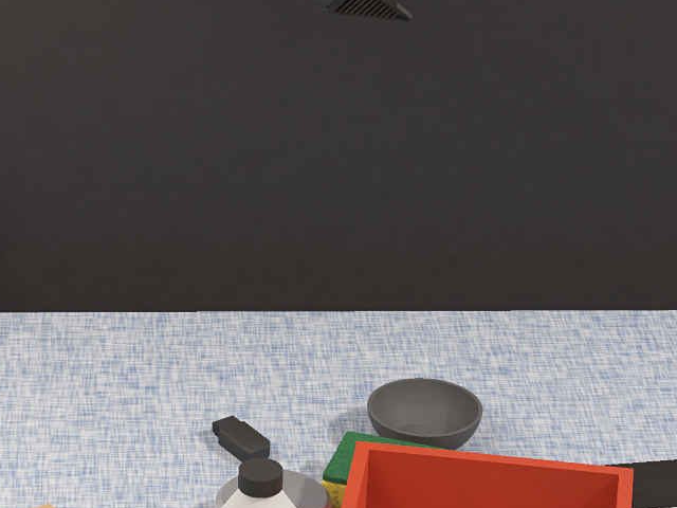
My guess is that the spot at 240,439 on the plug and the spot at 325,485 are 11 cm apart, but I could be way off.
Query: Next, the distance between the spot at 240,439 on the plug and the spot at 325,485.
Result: 10 cm
